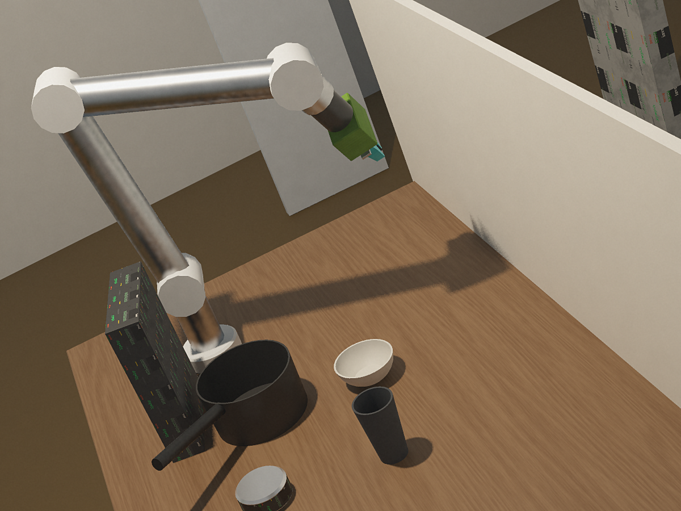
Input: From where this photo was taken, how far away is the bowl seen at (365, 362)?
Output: 7 ft.
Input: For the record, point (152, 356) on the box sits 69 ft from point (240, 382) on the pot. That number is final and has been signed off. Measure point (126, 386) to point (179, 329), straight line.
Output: 0.6 ft.
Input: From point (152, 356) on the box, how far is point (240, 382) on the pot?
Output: 69 ft can't be right. It looks like about 0.8 ft.
